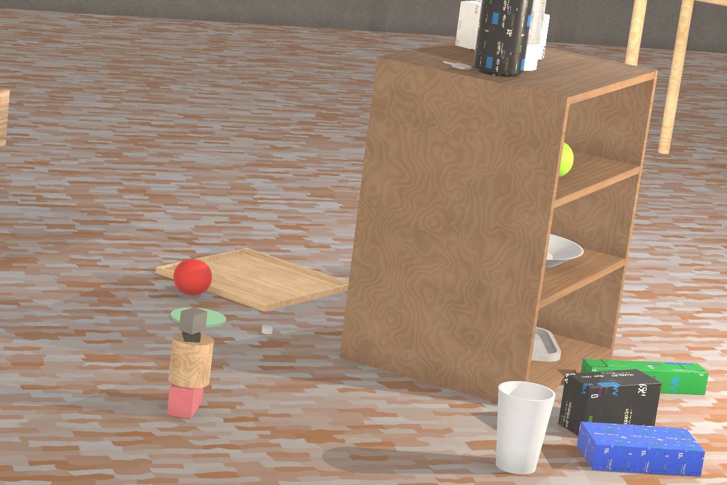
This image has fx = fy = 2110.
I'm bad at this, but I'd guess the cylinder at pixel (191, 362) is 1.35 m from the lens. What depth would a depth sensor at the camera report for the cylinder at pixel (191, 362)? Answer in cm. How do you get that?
Actual size ≈ 5.6 cm
Opposite edges: (170, 358), (211, 362)
Size in the image = √((211 − 170)² + (362 − 358)²) = 41 px
Distance = focal length × actual size ÷ size in the image = 2110 × 5.6 ÷ 41 = 288.2 cm
